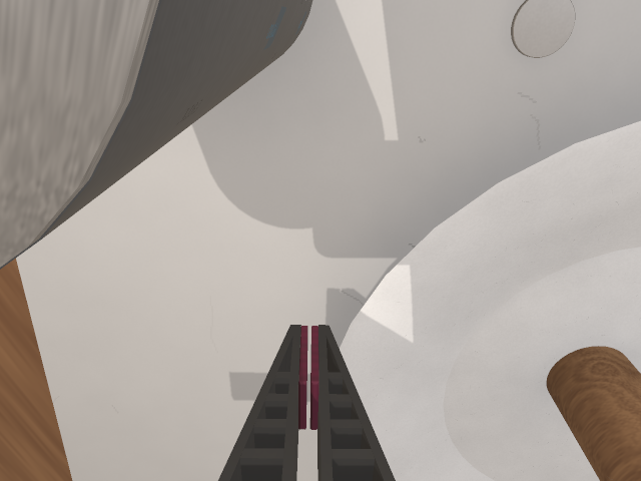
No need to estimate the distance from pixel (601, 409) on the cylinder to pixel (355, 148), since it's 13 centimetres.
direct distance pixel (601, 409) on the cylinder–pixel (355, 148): 13 centimetres
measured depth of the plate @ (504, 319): 17 centimetres
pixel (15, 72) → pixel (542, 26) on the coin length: 15 centimetres
